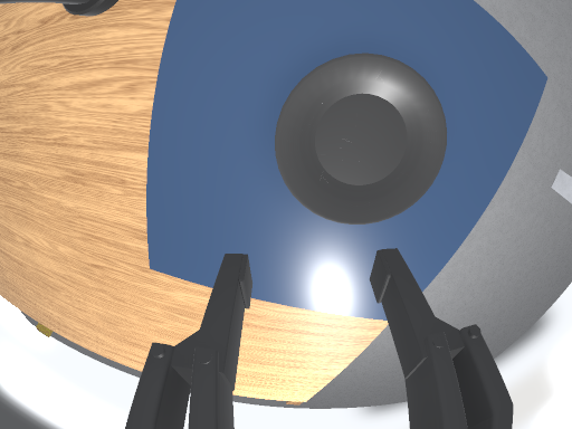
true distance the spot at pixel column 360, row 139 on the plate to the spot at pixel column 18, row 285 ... 92.8 centimeters
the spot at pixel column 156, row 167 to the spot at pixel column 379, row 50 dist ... 23.6 centimeters
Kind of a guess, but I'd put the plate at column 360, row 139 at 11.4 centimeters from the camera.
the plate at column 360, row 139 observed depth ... 20.8 centimeters
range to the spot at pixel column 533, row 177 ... 108.8 centimeters
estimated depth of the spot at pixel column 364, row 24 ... 15.6 centimeters
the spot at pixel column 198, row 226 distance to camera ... 26.8 centimeters
